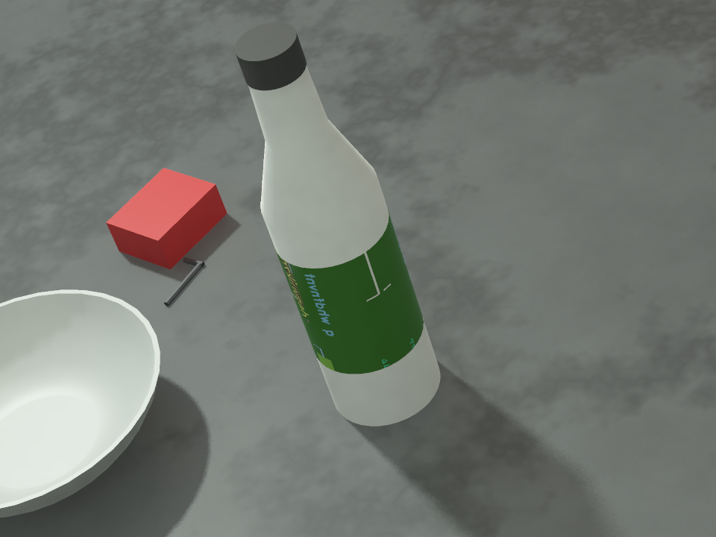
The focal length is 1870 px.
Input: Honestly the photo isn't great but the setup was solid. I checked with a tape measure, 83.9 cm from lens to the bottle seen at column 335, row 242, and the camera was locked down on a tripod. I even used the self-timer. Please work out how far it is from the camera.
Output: 83.9 cm
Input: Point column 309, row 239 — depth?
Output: 83.8 cm
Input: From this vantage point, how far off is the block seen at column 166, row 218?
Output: 104.9 cm
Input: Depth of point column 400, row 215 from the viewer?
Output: 103.4 cm
